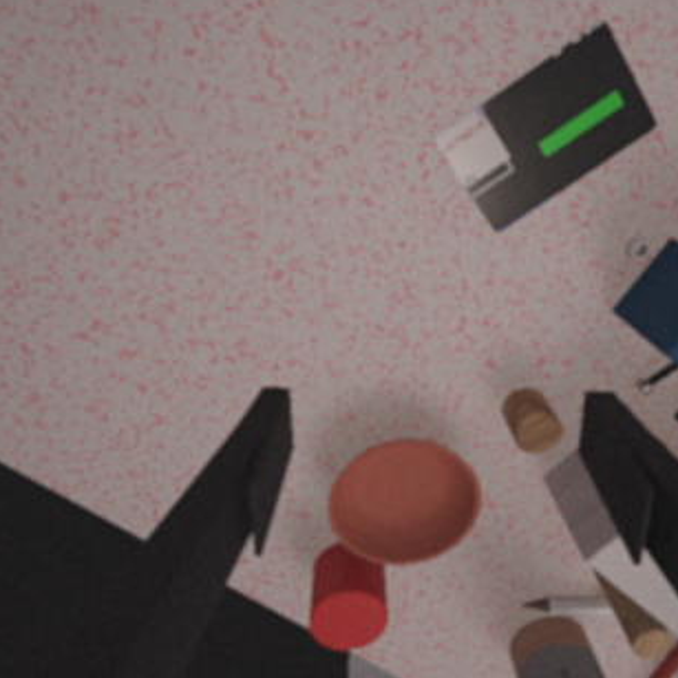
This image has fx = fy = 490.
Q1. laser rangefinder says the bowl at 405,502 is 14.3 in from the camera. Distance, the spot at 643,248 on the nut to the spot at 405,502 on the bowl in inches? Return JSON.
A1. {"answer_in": 9}

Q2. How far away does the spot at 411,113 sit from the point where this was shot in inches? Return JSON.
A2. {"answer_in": 9.5}

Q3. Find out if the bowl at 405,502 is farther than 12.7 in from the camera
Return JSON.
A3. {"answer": true}

